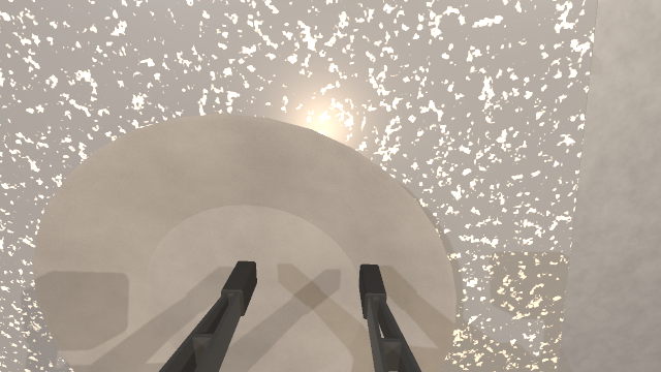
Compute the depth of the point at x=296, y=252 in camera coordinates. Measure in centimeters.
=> 17.3
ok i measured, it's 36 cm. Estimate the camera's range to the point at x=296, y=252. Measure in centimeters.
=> 36
